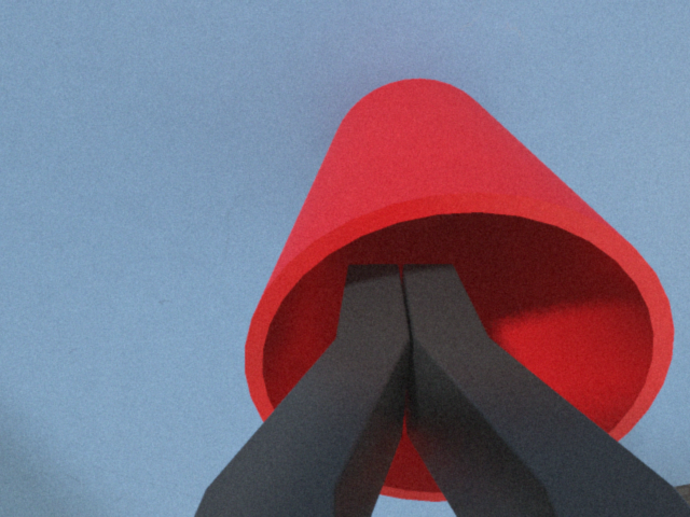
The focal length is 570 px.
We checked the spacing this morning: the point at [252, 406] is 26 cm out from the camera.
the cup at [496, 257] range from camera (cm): 17
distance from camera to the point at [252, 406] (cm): 26
